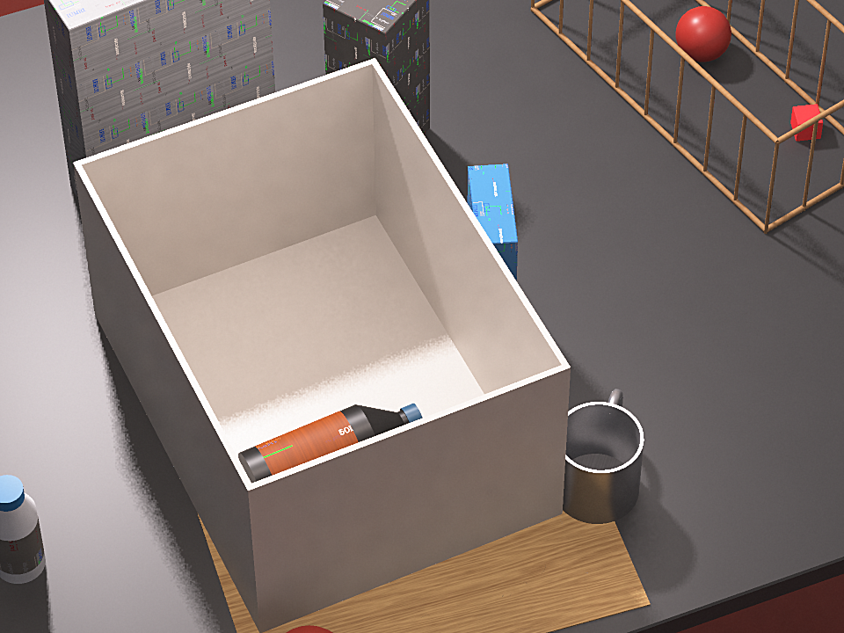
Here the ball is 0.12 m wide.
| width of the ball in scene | 0.12 m |
